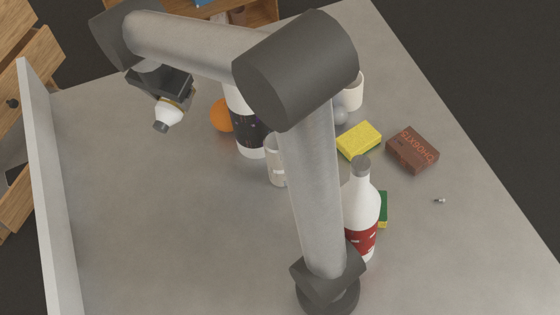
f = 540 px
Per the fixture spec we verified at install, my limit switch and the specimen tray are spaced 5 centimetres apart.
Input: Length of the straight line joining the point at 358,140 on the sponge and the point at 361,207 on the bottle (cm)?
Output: The distance is about 31.4 centimeters.
